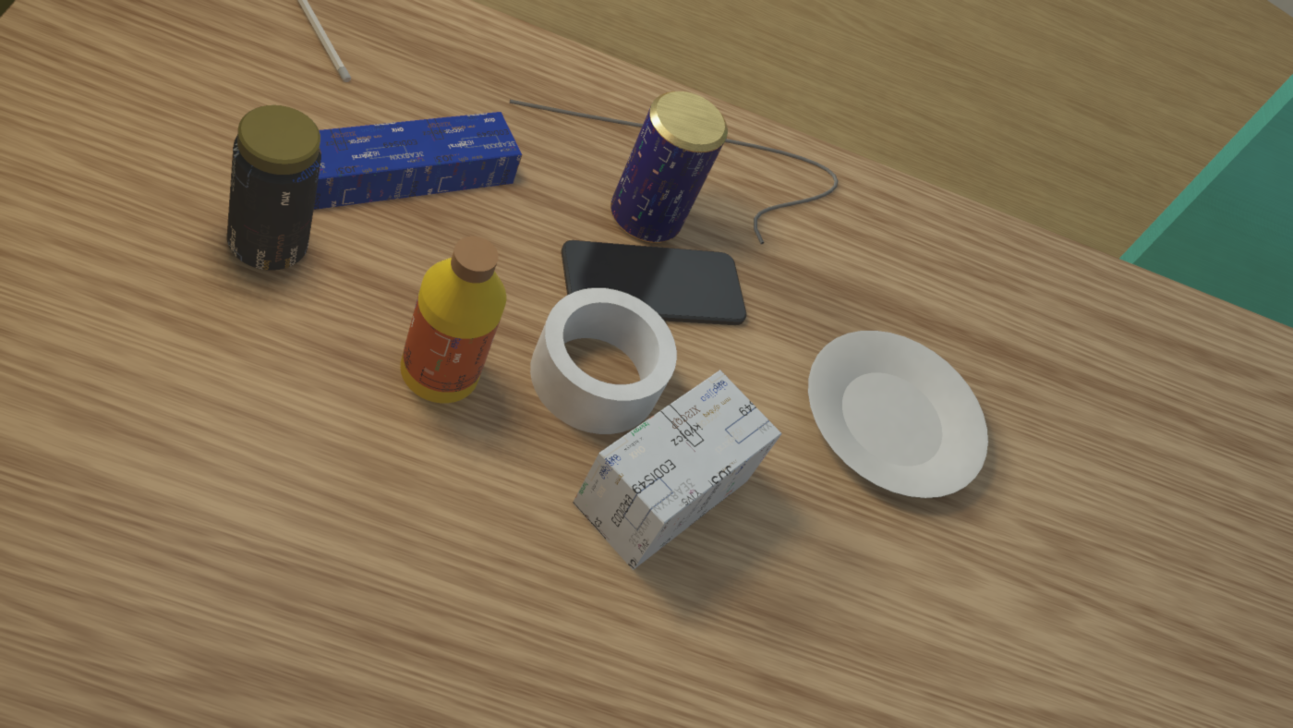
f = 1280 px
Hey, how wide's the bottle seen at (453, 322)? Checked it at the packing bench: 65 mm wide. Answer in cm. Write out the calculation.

Physical size = 6.5 cm (from the question)
No estimate is needed, so the answer is 6.5 cm.
